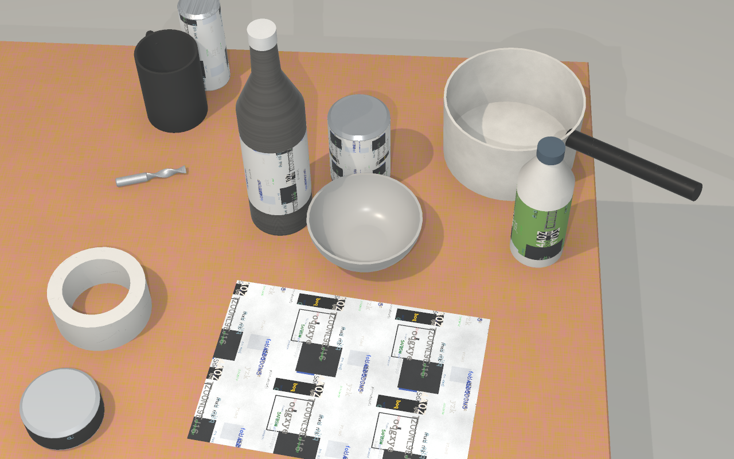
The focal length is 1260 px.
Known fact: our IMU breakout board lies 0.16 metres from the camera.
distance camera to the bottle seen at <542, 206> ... 1.38 metres
